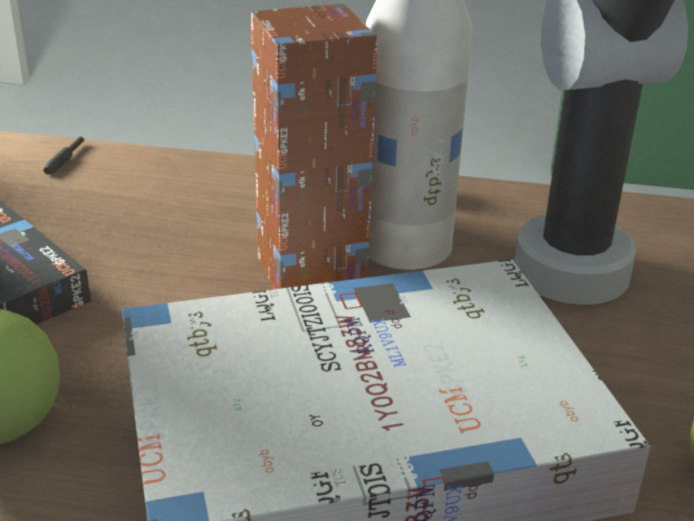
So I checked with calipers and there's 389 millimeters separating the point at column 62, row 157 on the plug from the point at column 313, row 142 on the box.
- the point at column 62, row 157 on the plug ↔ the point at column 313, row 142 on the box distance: 389 millimeters
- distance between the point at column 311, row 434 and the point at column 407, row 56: 330 millimeters
